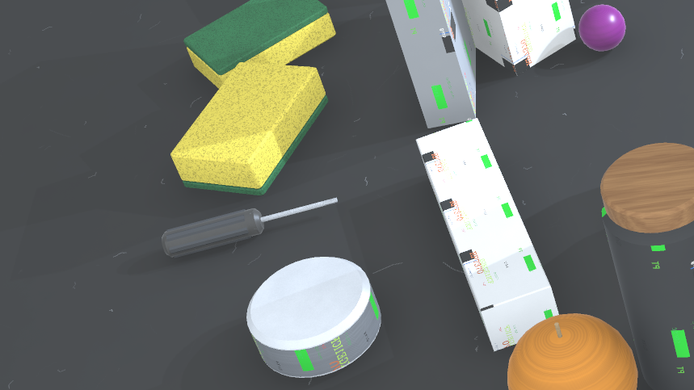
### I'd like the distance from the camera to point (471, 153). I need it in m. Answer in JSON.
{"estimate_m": 1.19}

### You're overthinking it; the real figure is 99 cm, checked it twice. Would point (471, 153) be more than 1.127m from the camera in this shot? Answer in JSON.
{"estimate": false}

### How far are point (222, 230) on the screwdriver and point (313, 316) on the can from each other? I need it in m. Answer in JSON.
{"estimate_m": 0.127}

